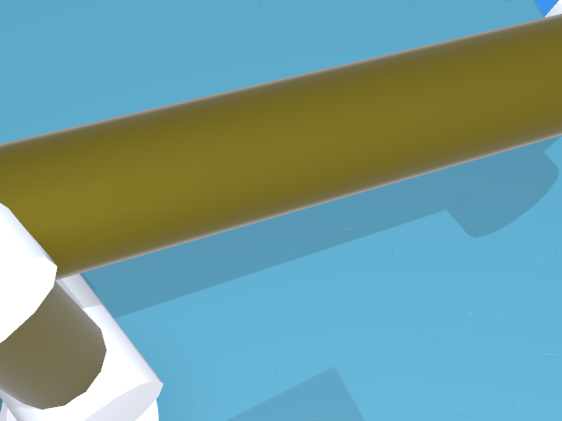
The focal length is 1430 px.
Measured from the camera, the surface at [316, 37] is 35 inches away.
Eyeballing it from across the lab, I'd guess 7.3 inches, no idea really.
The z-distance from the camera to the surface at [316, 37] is 35 inches.
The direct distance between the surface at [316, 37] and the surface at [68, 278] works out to 11.5 inches.
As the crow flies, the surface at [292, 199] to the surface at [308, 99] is 1.4 inches.
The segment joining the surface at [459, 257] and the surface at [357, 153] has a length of 13 inches.
